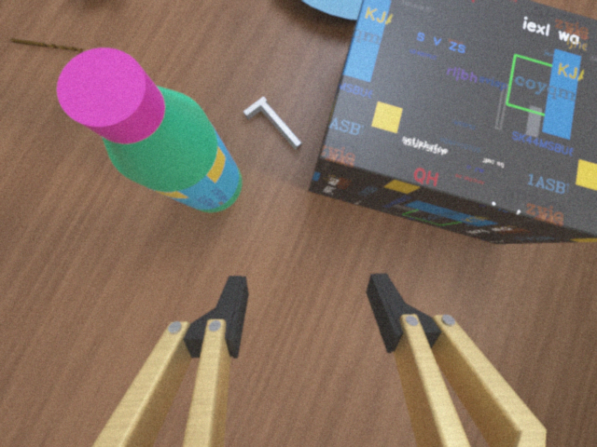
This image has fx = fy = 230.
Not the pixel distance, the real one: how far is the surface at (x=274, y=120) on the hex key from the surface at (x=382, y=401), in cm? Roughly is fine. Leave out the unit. 25
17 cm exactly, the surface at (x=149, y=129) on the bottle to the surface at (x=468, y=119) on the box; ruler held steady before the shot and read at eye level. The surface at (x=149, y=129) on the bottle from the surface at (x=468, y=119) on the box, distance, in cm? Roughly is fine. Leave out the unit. 17
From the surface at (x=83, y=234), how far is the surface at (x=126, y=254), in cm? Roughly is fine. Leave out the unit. 4
